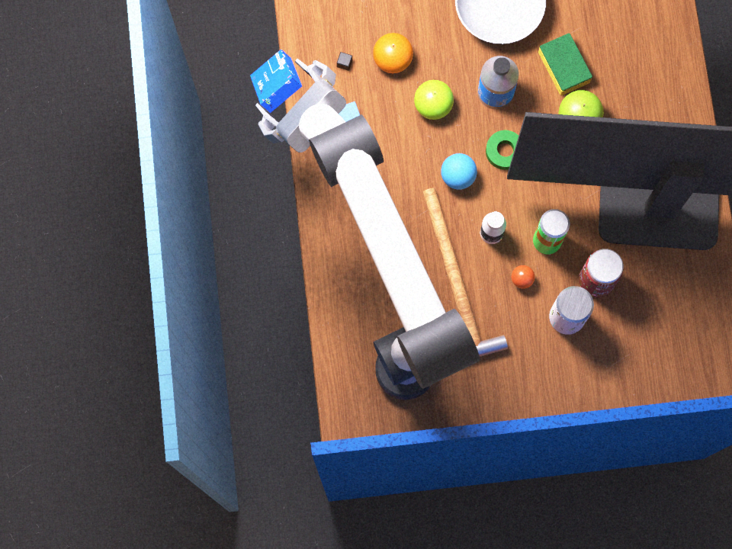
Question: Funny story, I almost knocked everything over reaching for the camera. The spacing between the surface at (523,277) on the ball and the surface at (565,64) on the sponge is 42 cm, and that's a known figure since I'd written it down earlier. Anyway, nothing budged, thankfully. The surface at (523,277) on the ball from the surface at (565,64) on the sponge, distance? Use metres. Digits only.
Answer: 0.42

